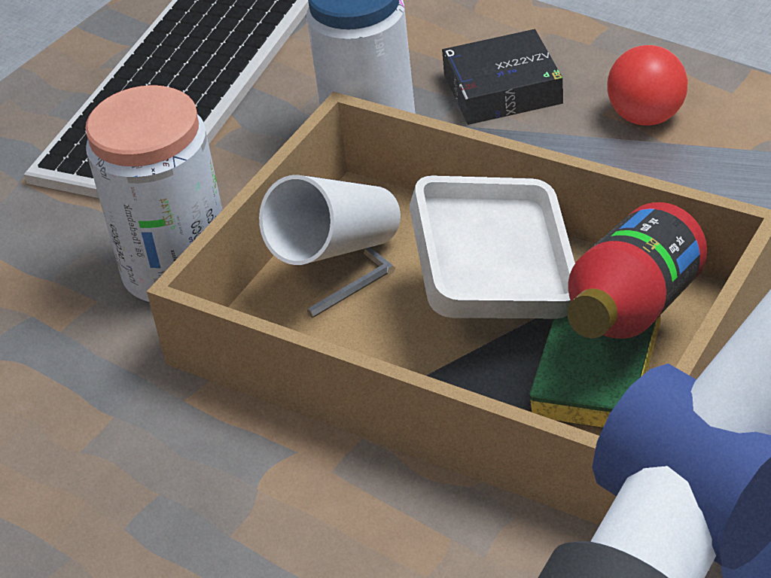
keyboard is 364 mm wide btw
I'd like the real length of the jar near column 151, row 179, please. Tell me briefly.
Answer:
Roughly 131 mm.
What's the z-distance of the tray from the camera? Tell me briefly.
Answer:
Roughly 1199 mm.
